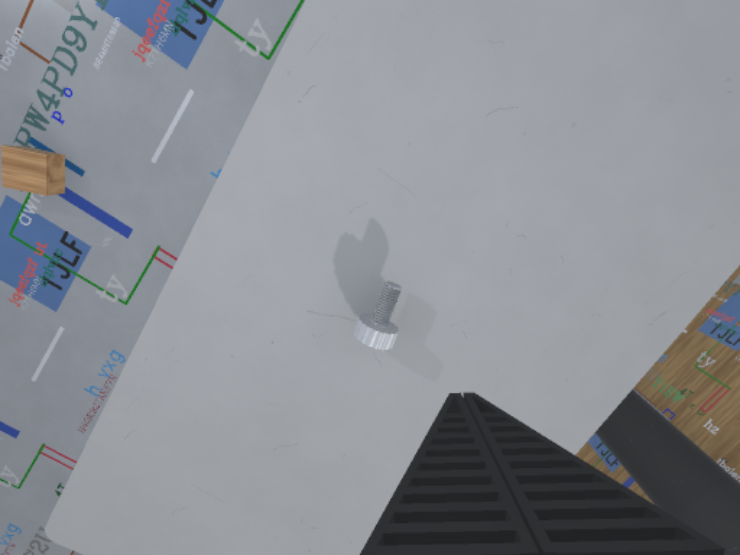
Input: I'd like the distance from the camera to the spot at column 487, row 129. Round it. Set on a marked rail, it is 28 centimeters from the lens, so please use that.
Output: 28 centimeters
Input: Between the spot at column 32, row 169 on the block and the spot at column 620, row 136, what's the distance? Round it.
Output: about 38 centimeters
